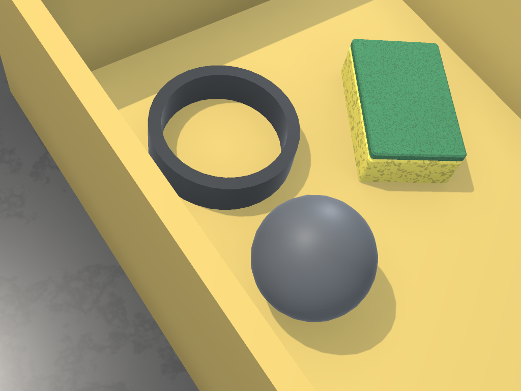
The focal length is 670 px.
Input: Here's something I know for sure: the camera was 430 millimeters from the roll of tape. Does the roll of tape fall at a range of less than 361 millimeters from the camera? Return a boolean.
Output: False
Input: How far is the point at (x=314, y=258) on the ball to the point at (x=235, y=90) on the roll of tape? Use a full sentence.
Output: From the point at (x=314, y=258) on the ball to the point at (x=235, y=90) on the roll of tape it is 154 millimeters.
